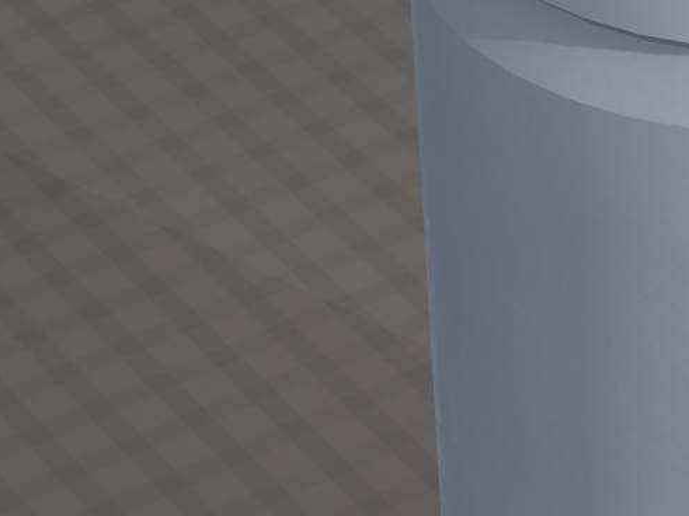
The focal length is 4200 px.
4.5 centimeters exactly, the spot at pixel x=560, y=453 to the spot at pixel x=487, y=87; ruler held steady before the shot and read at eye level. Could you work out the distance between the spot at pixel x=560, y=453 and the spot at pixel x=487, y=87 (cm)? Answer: 4.5 centimeters.
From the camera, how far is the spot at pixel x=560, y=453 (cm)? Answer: 45.6 centimeters.
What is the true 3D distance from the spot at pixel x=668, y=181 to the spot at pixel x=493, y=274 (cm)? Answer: 3.1 centimeters.
